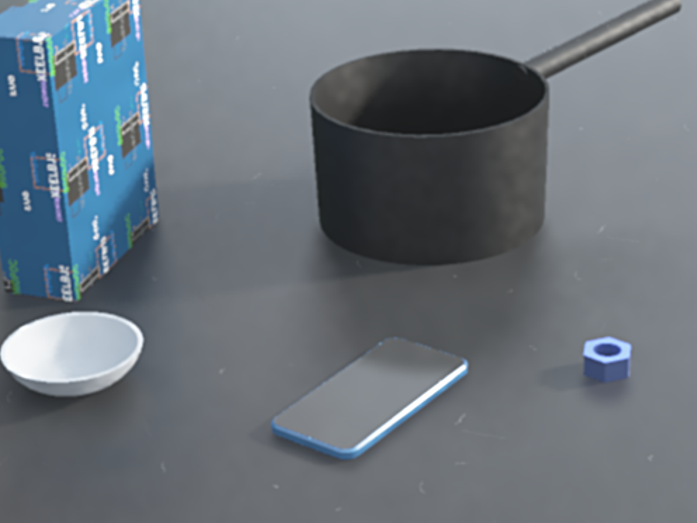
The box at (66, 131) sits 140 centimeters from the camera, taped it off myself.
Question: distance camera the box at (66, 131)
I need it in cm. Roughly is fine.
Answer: 140

